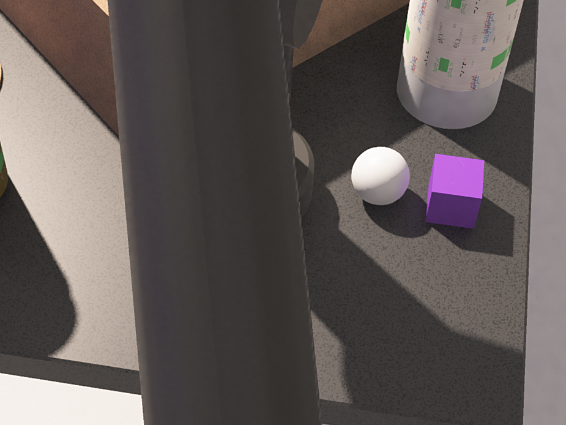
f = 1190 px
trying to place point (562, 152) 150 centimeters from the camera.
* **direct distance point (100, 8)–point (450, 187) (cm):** 26
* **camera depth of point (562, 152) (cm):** 179
